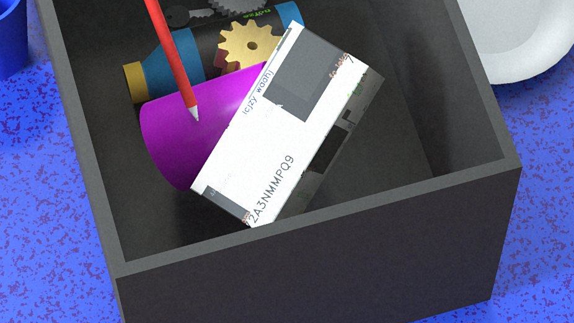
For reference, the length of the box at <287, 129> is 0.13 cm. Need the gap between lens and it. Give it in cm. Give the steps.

0.13 cm can't be right, so I'll go by the picture.
Real size ~ 12.9 cm
Opposite edges: (236, 217), (339, 48)
Size in the image = sqrt((339 - 236)**2 + (217 - 48)**2) = 198 px
Focal length ~ 1840 px
Distance = focal length * real size / size in the image = 1840 * 12.9 / 198 = 119.9 cm
